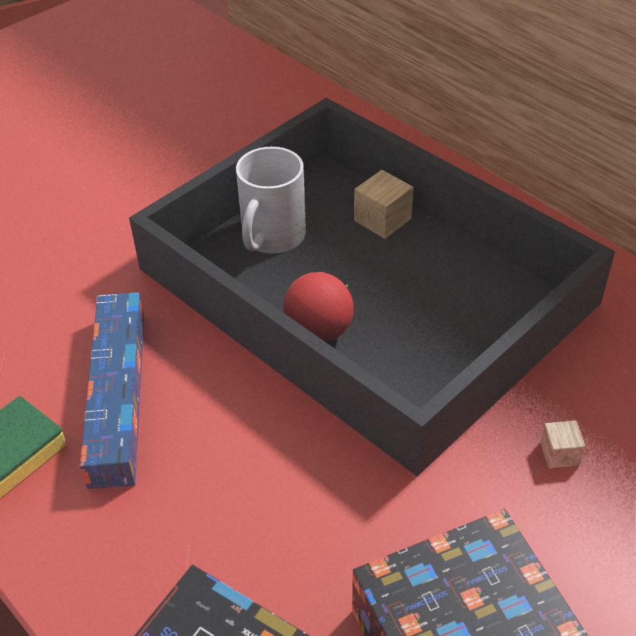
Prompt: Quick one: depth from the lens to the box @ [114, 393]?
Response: roughly 91.2 cm

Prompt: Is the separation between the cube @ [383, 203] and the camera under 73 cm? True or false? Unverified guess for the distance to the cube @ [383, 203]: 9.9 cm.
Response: false

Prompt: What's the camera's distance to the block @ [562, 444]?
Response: roughly 87.1 cm

